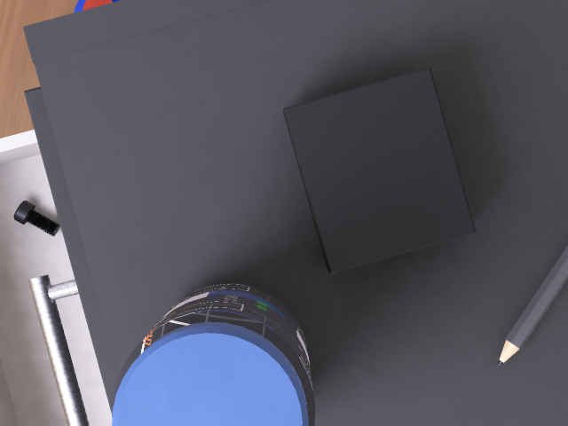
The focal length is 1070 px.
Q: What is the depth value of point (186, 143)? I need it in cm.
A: Roughly 48.4 centimetres.
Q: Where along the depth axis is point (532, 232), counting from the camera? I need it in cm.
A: Roughly 48.5 centimetres.
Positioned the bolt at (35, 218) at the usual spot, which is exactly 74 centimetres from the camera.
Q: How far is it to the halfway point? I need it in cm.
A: 37 centimetres.
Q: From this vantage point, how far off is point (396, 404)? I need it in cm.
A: Roughly 49 centimetres.
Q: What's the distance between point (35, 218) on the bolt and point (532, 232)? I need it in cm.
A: Roughly 38.1 centimetres.
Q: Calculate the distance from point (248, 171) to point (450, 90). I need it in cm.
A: Roughly 9.8 centimetres.
